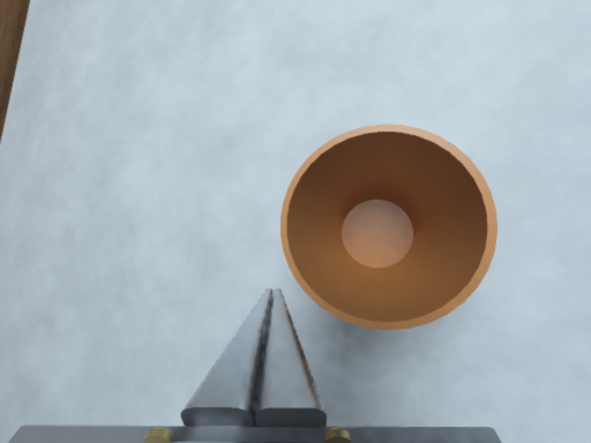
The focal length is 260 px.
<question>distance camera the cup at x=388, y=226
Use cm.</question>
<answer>19.7 centimeters</answer>
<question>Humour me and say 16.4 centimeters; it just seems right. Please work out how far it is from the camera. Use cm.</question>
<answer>19.7 centimeters</answer>
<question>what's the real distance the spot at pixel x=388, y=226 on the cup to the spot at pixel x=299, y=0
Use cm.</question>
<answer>21.8 centimeters</answer>
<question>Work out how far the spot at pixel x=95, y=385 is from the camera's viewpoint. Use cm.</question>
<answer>27.1 centimeters</answer>
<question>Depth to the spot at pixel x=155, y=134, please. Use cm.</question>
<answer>27.5 centimeters</answer>
